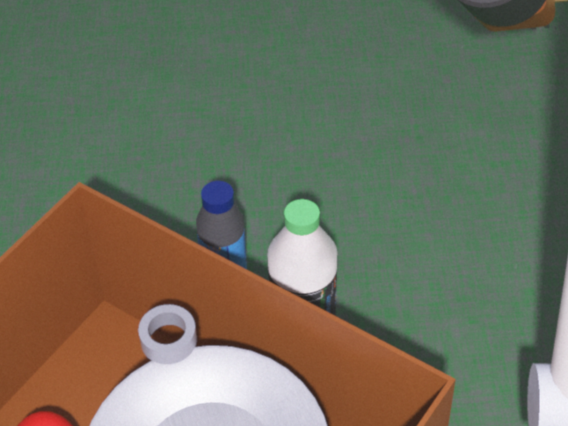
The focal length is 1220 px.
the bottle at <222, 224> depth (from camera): 113.5 centimeters
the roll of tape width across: 4.6 centimeters
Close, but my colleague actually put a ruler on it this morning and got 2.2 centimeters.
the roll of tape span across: 2.2 centimeters
